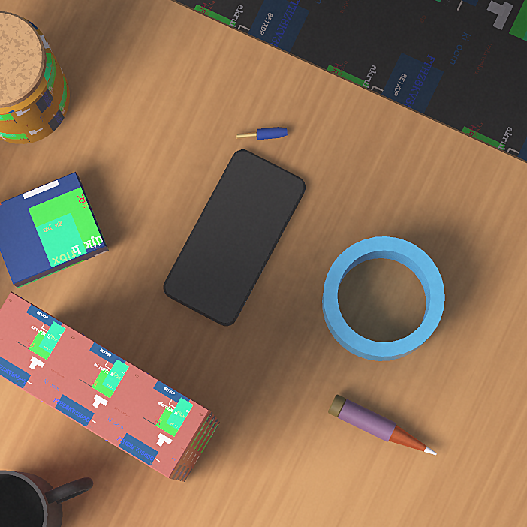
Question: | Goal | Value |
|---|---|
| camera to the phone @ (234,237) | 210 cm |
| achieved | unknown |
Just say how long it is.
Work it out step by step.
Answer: Depth ≈ 155.1 cm
Opposite edges: (195, 310), (273, 163)
Span in the image = √((273 − 195)² + (310 − 163)²) = 166 px
Focal length ≈ 1820 px
Physical span = depth × span in the image ÷ focal length = 155.1 × 166 ÷ 1820 = 14.1 cm
